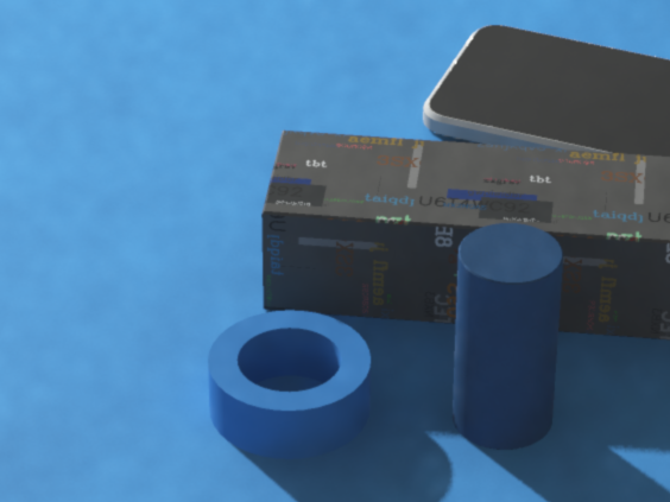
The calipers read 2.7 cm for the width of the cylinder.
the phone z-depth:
86.7 cm
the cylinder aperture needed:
2.7 cm
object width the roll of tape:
4.3 cm
